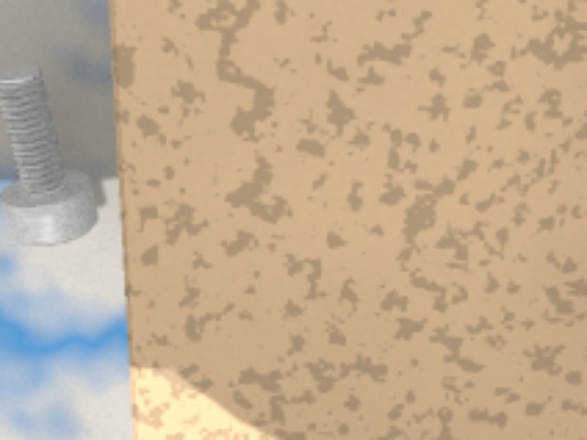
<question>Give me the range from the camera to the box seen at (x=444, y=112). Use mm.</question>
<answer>about 152 millimeters</answer>
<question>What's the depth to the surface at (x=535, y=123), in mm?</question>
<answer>about 152 millimeters</answer>
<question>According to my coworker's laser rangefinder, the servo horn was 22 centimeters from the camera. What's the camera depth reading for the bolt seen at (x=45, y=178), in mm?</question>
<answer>about 217 millimeters</answer>
